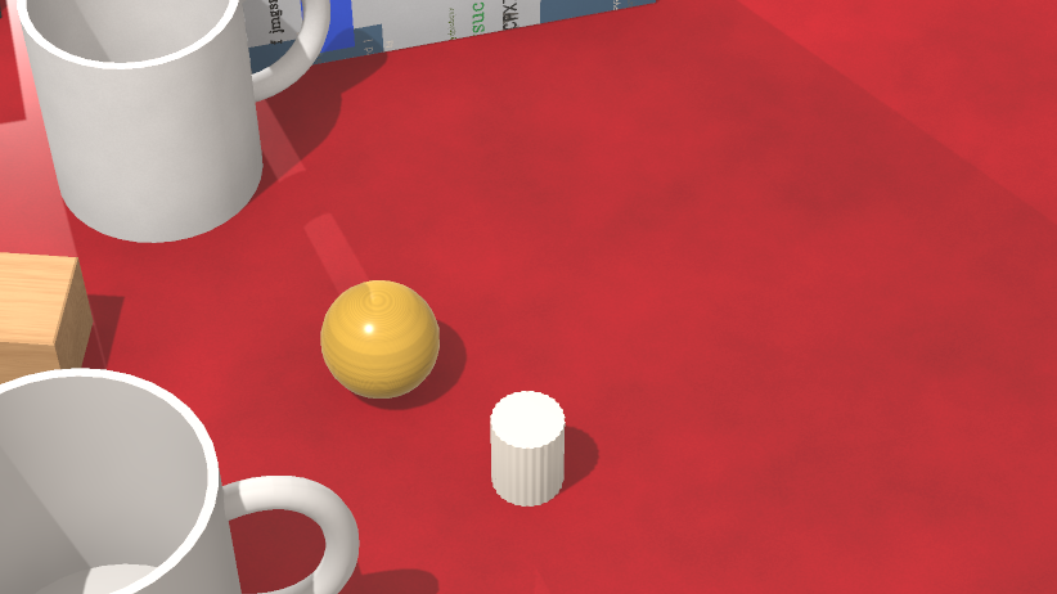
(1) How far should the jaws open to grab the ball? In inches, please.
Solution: Just about 1.5 in.
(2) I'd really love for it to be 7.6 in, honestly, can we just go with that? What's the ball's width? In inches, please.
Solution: Around 1.5 in, I'd say.
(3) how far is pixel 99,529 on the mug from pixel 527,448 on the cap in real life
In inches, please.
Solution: About 5.3 in, straight-line.
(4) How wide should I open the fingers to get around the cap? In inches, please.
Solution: My estimate is 0.9 in.
